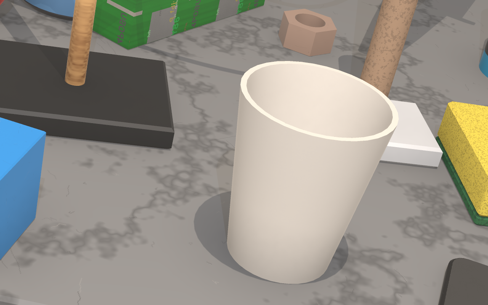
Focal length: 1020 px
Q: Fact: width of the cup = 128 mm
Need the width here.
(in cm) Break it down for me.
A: Real span = 12.8 cm (your figure)
No estimate is needed, so the answer is 12.8 cm.
